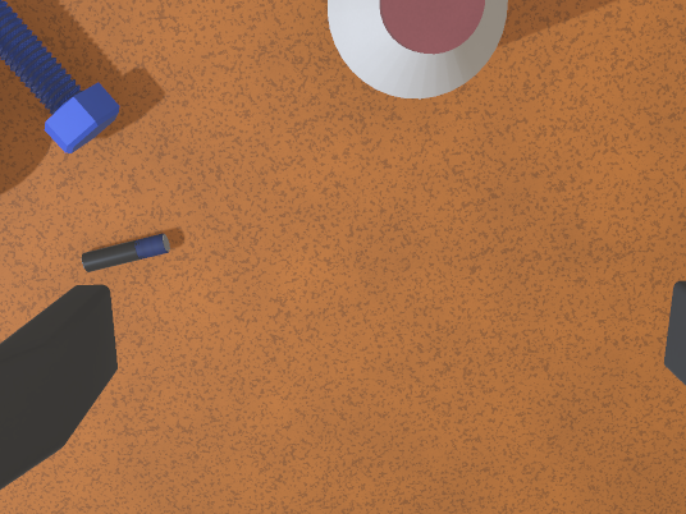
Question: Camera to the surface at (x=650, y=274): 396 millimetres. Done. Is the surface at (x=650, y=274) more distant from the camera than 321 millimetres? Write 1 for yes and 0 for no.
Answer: 1

